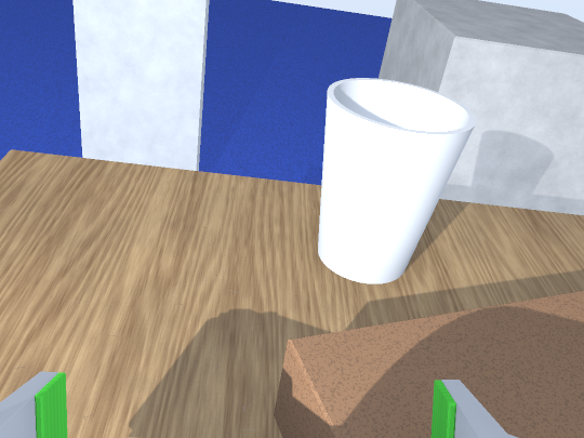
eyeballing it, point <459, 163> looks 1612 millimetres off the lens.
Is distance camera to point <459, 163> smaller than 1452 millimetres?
Yes.
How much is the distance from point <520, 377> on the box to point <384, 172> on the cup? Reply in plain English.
Straight-line distance, point <520, 377> on the box to point <384, 172> on the cup: 101 millimetres.
